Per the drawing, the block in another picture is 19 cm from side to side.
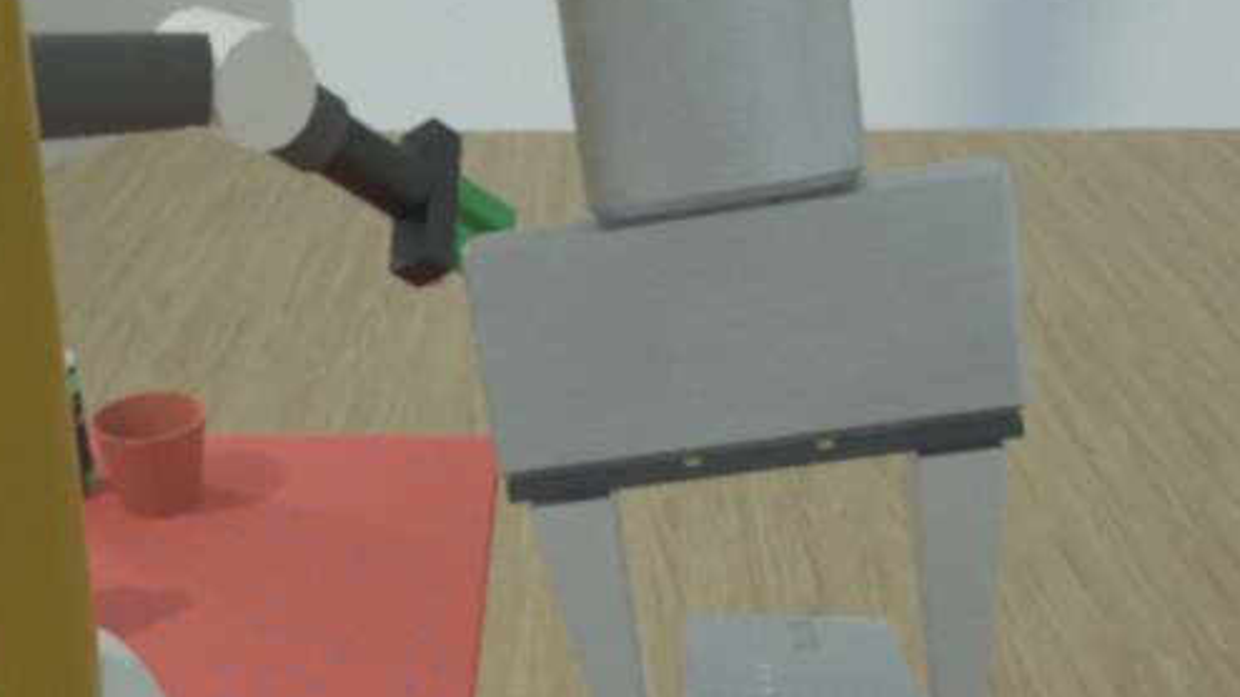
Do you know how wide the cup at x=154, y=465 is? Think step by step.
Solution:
Depth ≈ 112.4 cm
Edge pixels: (103, 455), (201, 455)
Size in the image = 201 - 103 = 98 px
Focal length ≈ 1410 px
True size = depth · size in the image / focal length = 112.4 · 98 / 1410 = 7.8 cm
